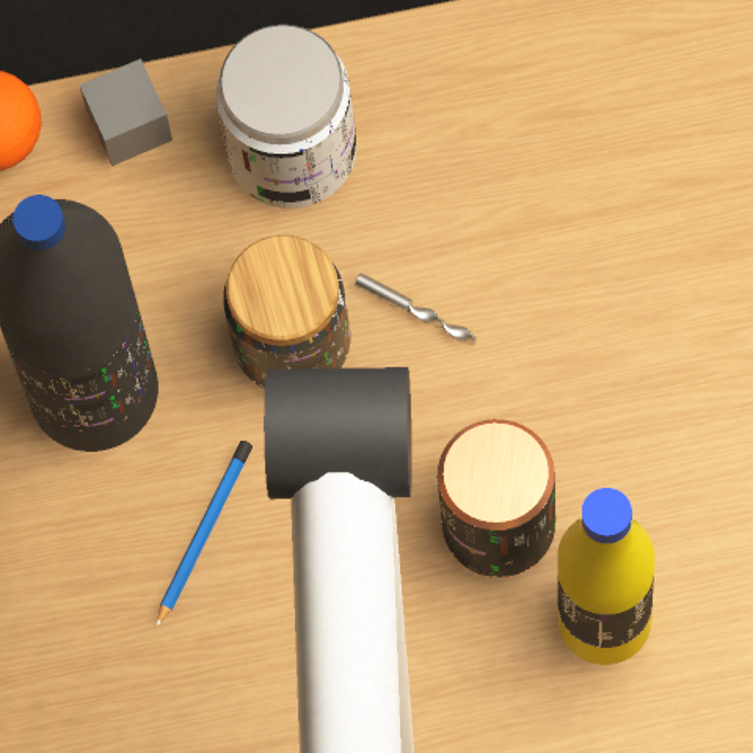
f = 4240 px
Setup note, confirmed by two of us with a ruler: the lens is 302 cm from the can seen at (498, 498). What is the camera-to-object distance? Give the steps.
Depth = 302.0 cm (given)
Answer: 302.0 cm
